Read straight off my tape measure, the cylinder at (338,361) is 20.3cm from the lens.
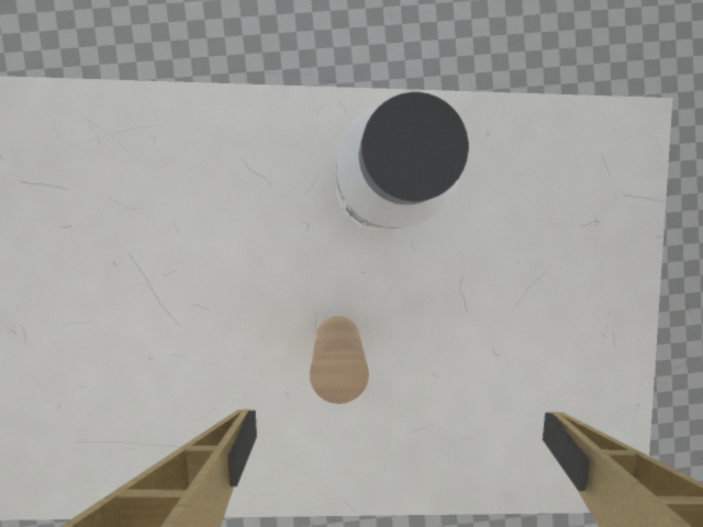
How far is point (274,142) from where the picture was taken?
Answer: 26.8cm
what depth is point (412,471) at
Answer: 28.7cm
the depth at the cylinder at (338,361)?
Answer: 20.3cm
